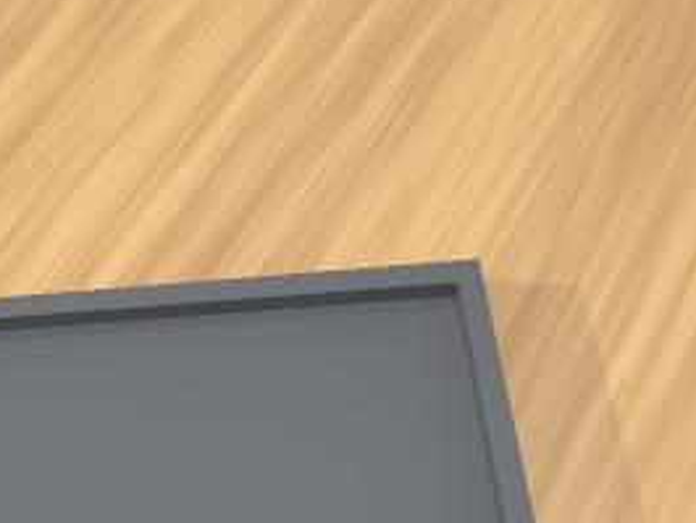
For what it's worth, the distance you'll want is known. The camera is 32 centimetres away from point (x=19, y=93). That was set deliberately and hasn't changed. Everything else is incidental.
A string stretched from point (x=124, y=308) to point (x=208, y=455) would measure 5 centimetres.
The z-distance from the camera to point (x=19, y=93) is 32 centimetres.
